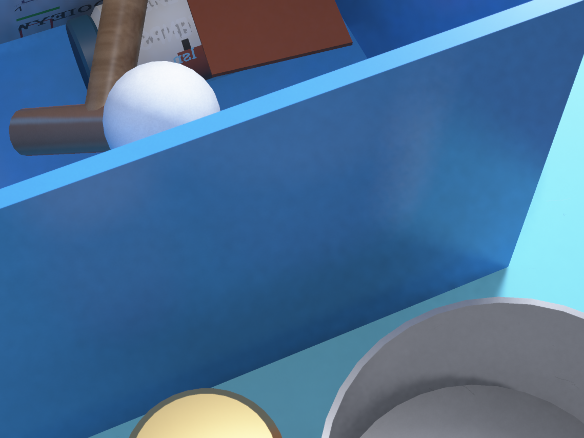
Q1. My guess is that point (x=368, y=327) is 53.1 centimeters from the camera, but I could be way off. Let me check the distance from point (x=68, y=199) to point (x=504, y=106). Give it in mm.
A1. About 188 mm

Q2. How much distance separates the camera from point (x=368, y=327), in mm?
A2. About 569 mm

